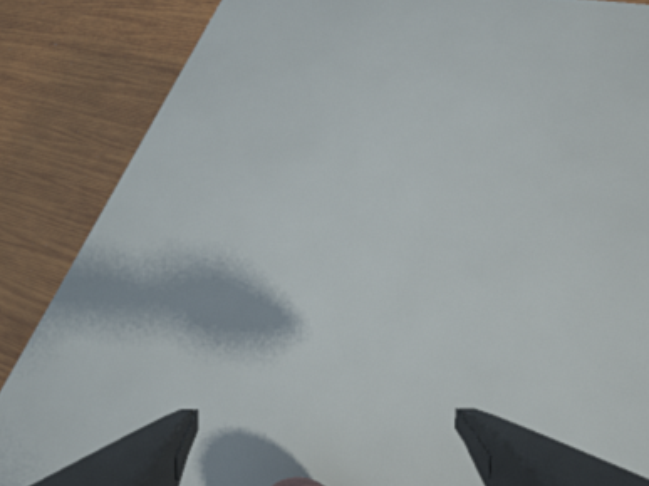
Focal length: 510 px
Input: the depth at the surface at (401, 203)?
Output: Around 28.2 centimeters
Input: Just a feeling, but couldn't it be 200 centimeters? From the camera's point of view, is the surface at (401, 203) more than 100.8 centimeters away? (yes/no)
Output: No
